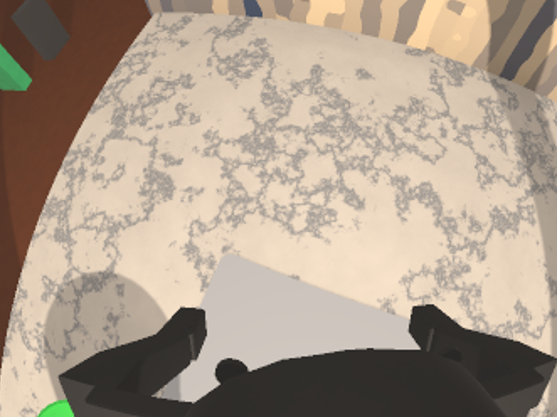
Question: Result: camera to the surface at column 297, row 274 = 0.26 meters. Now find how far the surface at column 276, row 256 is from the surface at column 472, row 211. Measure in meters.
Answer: It comes to 0.192 meters.

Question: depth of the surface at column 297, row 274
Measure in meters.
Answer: From what you told me, 0.26 meters.

